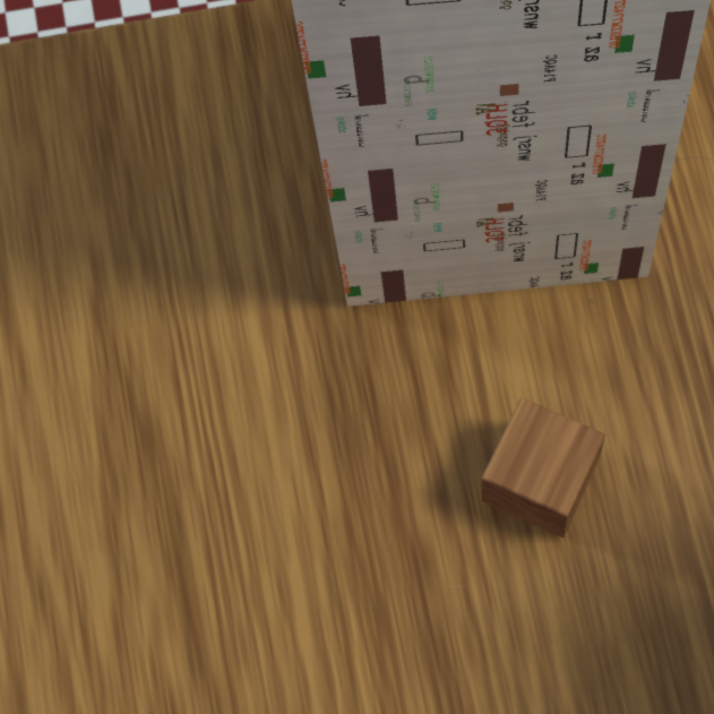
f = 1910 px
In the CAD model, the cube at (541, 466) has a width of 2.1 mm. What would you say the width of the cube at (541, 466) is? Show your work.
2.1 mm can't be right, so I'll go by the picture.
Depth ≈ 41.1 cm
Endpoints: (497, 446), (586, 487)
Size in pixels = √((586 − 497)² + (487 − 446)²) = 98 px
Real size = depth × size in pixels ÷ focal length = 41.1 × 98 ÷ 1910 = 2.1 cm
